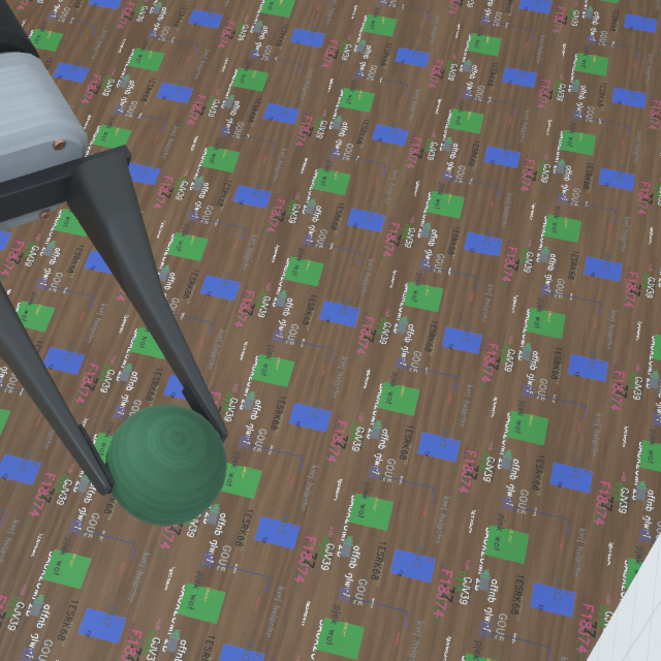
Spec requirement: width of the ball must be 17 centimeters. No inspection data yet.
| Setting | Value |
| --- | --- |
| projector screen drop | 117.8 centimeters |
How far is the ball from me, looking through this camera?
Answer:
approximately 41.6 centimeters
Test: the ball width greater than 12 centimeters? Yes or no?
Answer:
no
